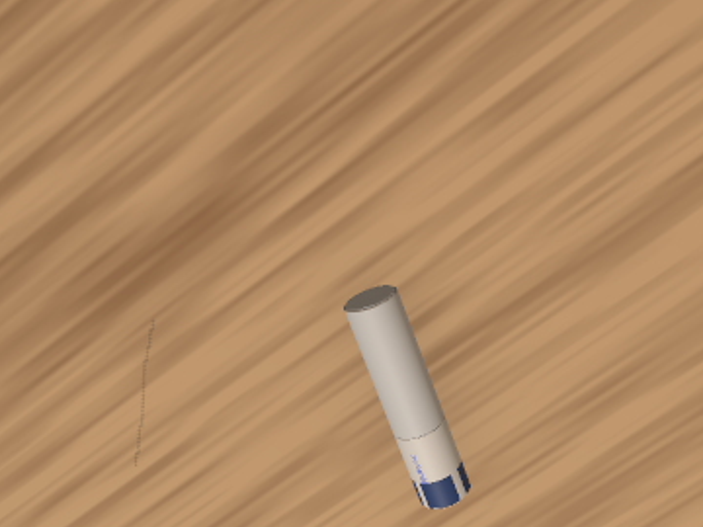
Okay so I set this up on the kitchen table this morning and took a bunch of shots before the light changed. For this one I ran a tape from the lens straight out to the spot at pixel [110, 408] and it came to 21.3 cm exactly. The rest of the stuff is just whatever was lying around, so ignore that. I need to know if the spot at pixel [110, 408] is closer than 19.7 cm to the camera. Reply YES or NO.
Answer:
NO
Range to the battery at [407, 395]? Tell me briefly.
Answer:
It's 19.4 cm away.
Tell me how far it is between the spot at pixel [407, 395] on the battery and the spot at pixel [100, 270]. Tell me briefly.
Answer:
I get 7.1 cm.
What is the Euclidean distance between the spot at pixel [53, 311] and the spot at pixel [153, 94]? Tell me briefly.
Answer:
I get 5.4 cm.
